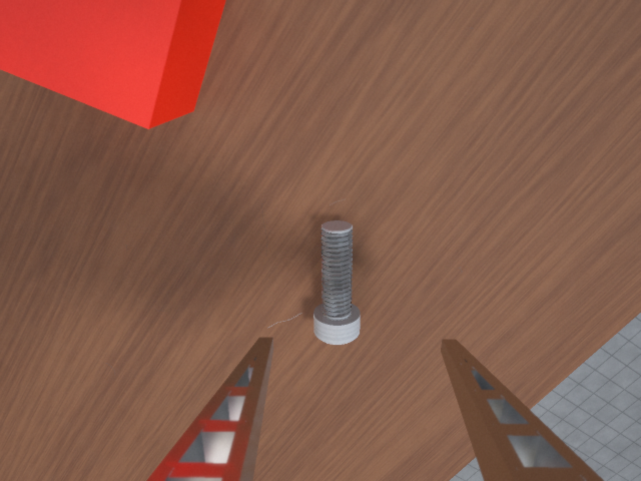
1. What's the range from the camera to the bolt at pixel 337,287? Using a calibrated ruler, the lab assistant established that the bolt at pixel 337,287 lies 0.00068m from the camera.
I think there's been a mix-up: it looks like 0.166m, not 0.00068m.
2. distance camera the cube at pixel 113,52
0.11m
